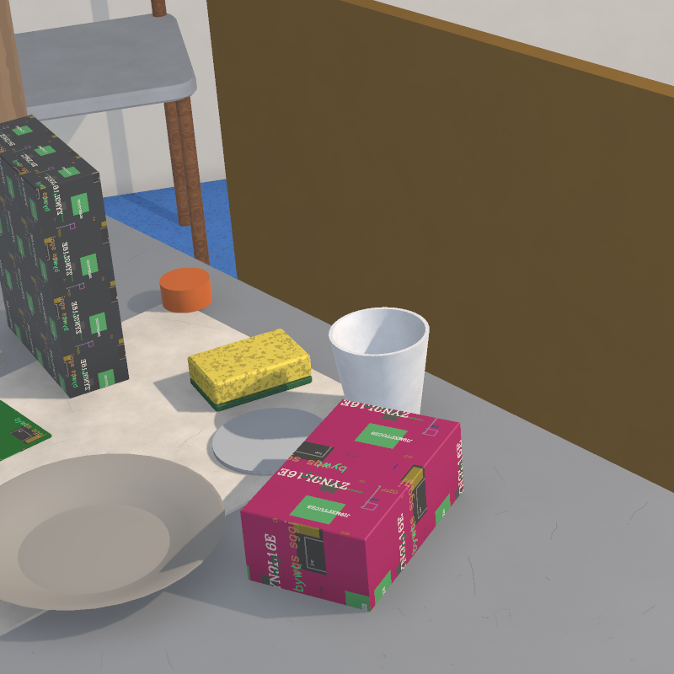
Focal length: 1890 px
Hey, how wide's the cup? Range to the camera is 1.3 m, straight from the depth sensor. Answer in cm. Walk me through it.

Distance from the camera ≈ 130.0 cm (given)
Opposite edges: (333, 352), (424, 363)
Size in the image = √((424 − 333)² + (363 − 352)²) = 92 px
True size = distance from the camera × size in the image ÷ focal length = 130.0 × 92 ÷ 1890 = 6.3 cm
